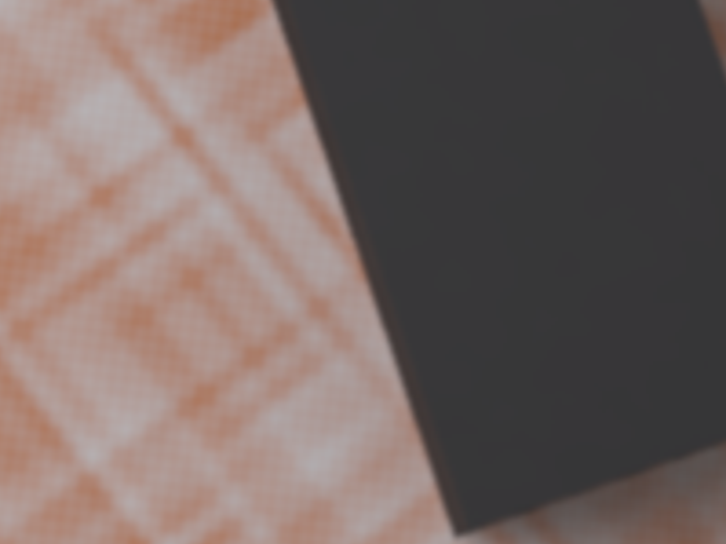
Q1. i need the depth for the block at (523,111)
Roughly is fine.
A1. 19 centimeters

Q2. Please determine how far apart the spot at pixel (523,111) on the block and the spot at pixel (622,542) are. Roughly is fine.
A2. 6 centimeters

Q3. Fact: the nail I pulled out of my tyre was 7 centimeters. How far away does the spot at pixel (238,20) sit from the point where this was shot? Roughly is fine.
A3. 24 centimeters

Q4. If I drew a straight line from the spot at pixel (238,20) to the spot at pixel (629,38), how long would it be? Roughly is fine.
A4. 6 centimeters

